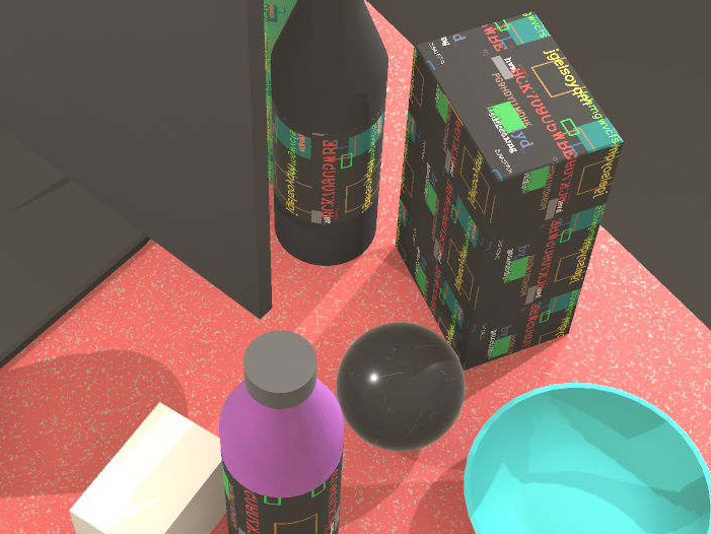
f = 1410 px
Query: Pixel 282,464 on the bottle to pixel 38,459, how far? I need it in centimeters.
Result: Roughly 19.4 cm
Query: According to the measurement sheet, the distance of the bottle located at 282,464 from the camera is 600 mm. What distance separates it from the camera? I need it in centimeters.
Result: 60 cm
